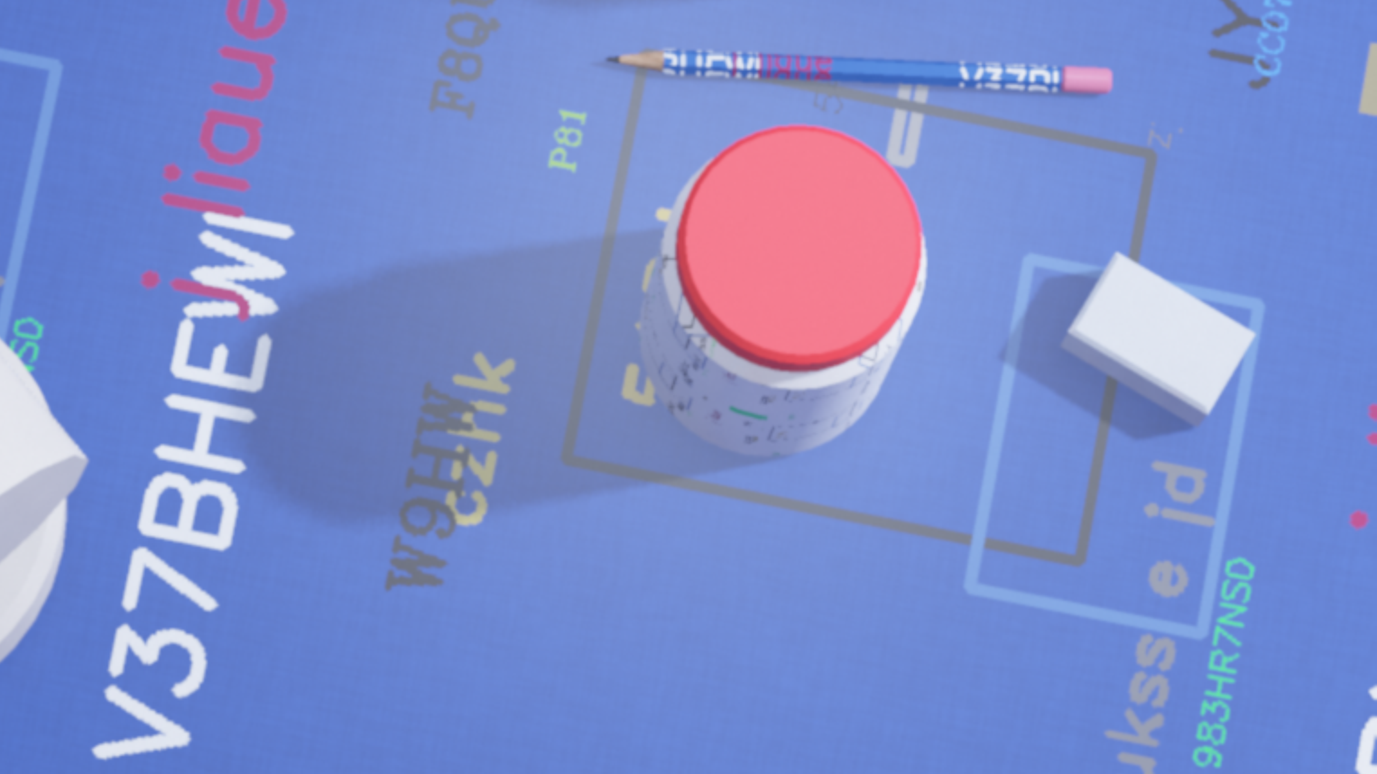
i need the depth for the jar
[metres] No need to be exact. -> 1.8
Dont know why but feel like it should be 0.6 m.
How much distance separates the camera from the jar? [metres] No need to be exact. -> 1.8
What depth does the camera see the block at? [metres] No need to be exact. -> 1.9
